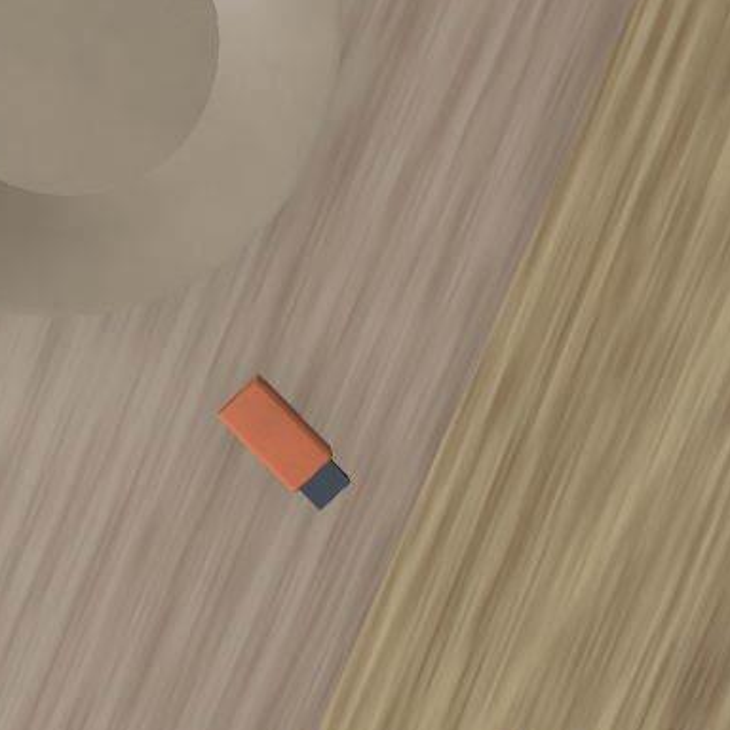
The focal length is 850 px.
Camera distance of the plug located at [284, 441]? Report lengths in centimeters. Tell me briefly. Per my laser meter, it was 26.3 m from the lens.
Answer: About 26.3 centimetres, going by the photo. Is 26.3 m a typo?
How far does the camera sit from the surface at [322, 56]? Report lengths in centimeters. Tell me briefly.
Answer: It's roughly 24.6 centimetres from the lens.
